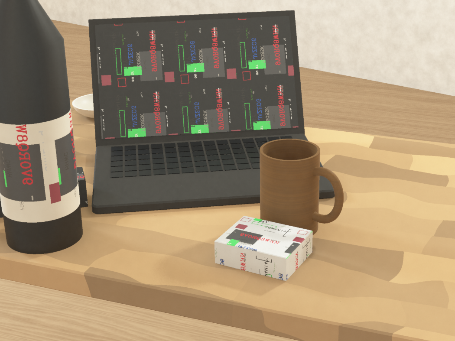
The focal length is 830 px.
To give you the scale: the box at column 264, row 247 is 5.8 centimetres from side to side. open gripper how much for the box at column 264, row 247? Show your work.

Real span = 5.8 cm (from the question)
There's nothing to calculate: the width is 5.8 cm.
